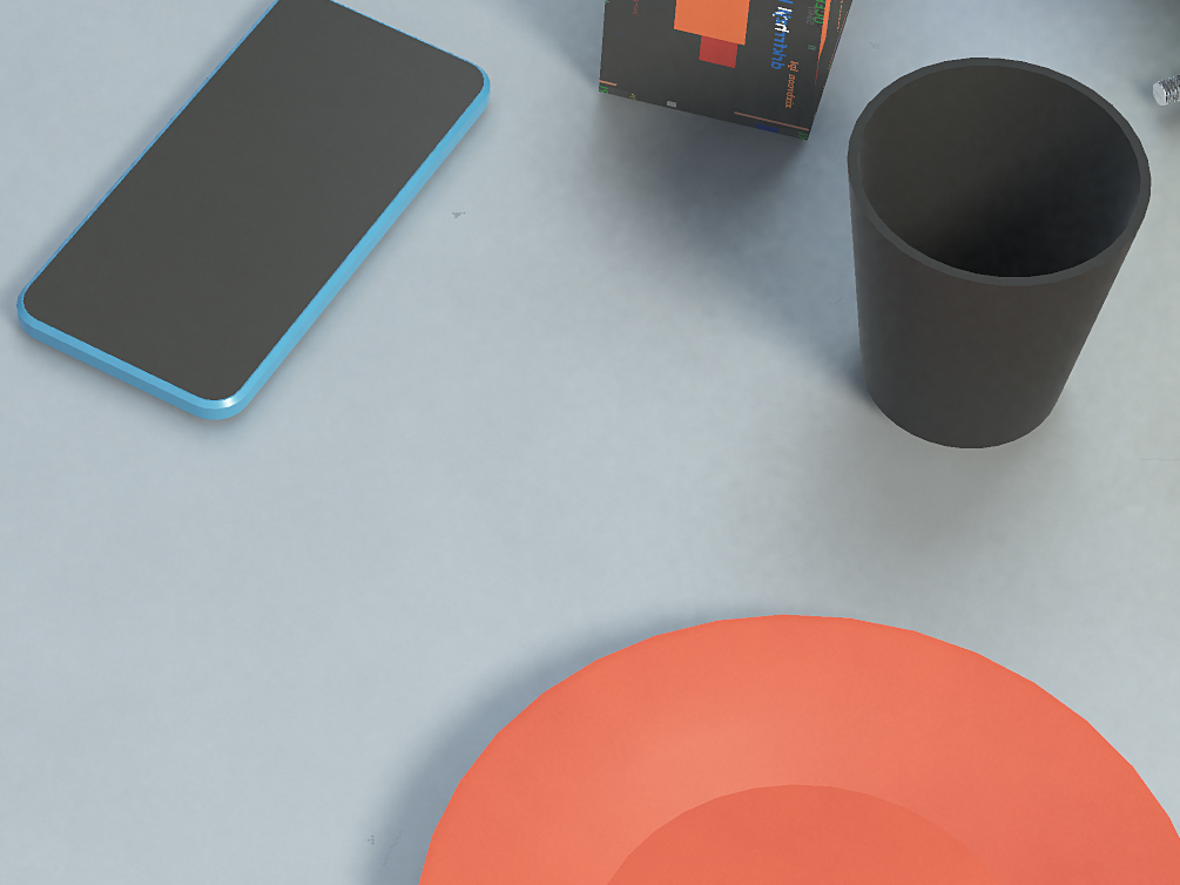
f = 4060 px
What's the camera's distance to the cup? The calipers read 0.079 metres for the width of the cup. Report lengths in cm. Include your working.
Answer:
Physical size ≈ 7.9 cm, as given
Edges: (849, 188), (1100, 307)
Apparent size = √((1100 − 849)² + (307 − 188)²) = 278 px
Distance = focal length × physical size ÷ apparent size = 4060 × 7.9 ÷ 278 = 115.4 cm
